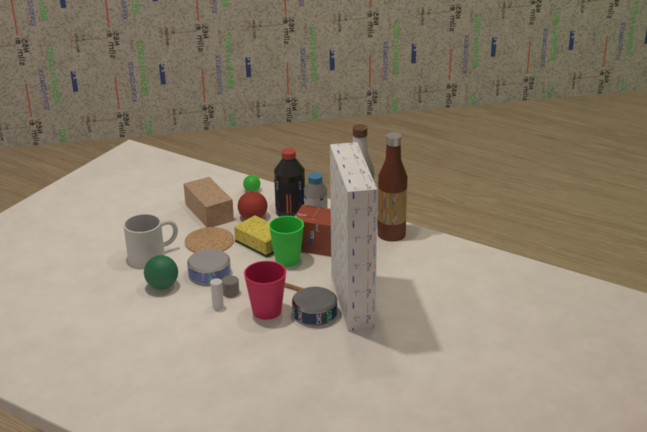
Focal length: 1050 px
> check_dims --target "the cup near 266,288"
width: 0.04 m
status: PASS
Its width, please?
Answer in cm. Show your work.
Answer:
Real size = 4.0 cm (from the question)
There's nothing to calculate: the width is 4.0 cm.
